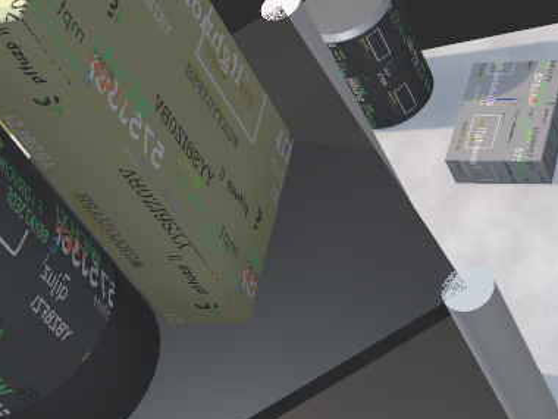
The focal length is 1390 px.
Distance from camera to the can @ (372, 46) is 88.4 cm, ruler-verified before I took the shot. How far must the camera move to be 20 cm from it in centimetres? 68.4 cm.
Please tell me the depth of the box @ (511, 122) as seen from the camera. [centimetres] 87 cm.
